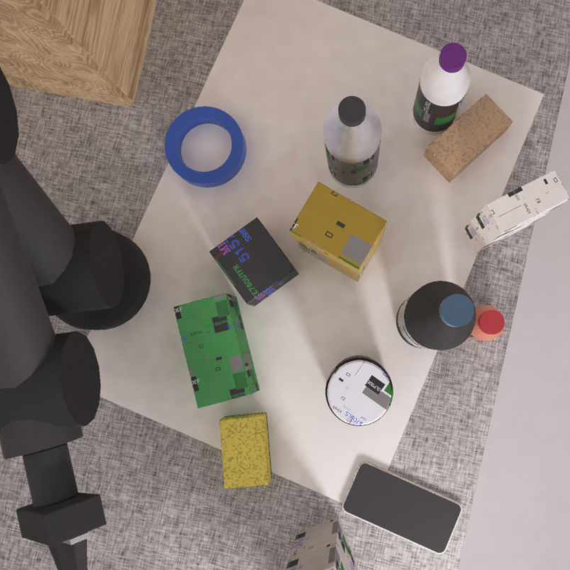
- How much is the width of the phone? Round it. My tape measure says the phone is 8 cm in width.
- 8 cm
